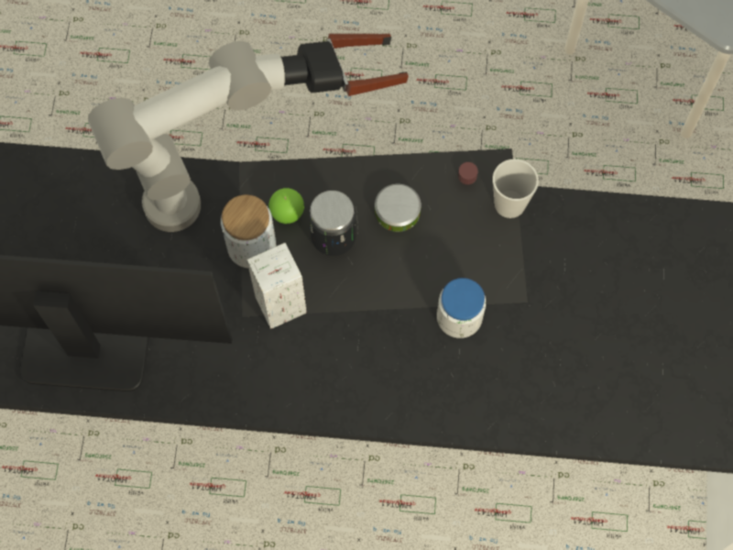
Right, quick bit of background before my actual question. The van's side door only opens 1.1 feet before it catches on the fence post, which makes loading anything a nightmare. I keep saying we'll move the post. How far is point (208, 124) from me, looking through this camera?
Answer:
Approximately 11.7 feet
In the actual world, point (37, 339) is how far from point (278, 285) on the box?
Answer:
Approximately 1.6 feet
